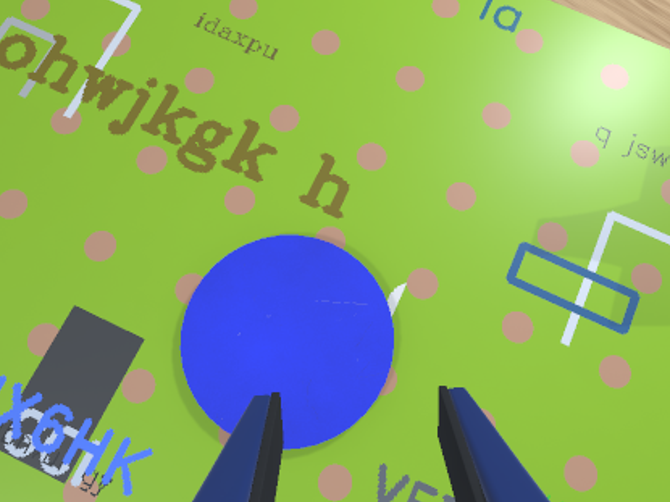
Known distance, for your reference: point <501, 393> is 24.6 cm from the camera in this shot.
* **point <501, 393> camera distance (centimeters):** 24.6
